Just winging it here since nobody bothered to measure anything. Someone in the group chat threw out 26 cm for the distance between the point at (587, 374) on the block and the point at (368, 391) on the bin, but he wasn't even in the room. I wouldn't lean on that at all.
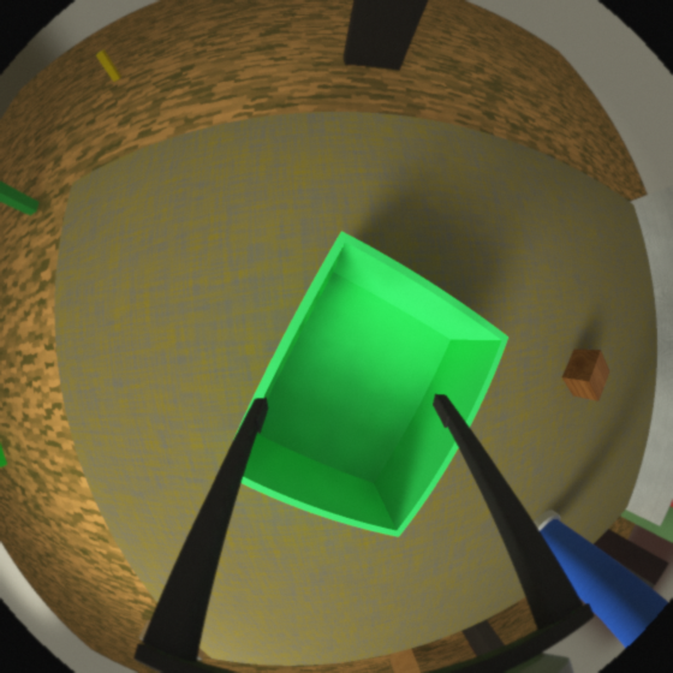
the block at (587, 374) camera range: 24.1 cm
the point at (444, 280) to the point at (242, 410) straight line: 24.5 cm
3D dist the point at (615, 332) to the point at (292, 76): 160 cm
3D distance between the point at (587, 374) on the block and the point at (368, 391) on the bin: 30.8 cm
